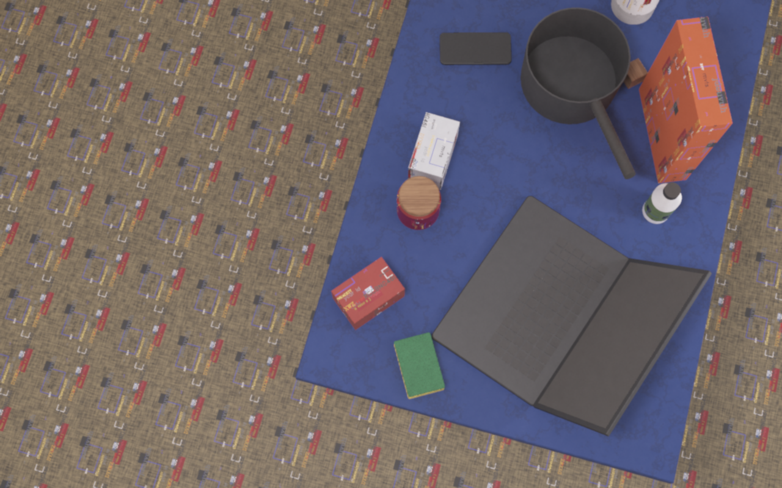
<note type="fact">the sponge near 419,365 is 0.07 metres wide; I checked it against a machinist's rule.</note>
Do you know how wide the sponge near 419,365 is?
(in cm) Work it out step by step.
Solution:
Actual span = 7.0 cm (your figure)
Answer: 7.0 cm
